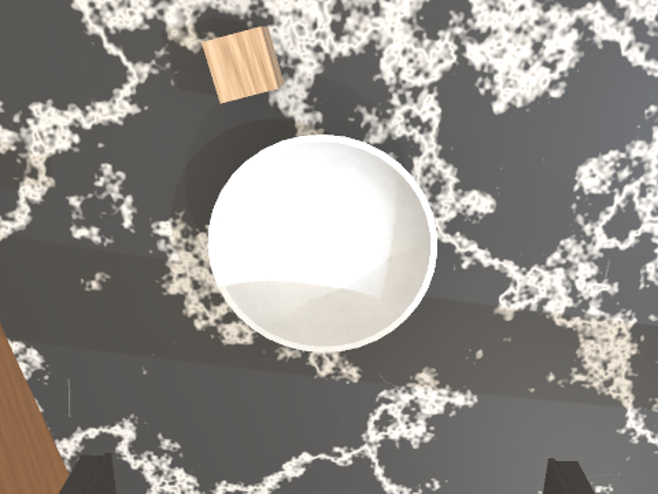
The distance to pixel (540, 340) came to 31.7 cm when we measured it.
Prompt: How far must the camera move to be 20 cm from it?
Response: 11.7 cm

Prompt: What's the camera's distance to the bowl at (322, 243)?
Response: 30 cm

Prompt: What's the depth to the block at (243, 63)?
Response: 25.5 cm

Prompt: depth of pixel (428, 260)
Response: 28.1 cm

